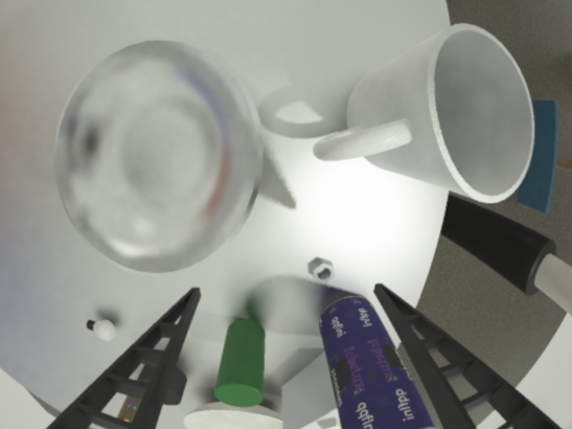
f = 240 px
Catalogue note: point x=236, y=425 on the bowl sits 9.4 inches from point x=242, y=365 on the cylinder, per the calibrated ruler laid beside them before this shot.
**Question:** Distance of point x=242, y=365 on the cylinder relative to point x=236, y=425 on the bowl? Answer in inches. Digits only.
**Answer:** 9.4

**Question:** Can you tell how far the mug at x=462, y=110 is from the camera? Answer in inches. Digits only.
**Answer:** 4.6

